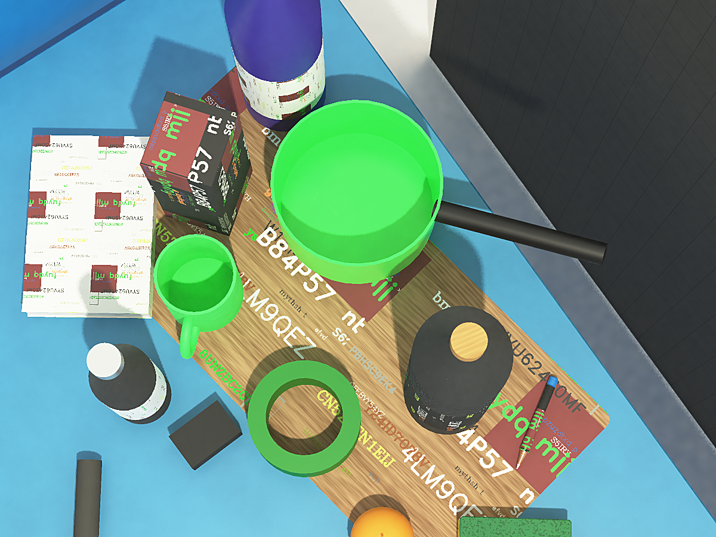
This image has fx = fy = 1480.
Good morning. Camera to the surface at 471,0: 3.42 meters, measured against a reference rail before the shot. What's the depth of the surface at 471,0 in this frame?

3.42 meters

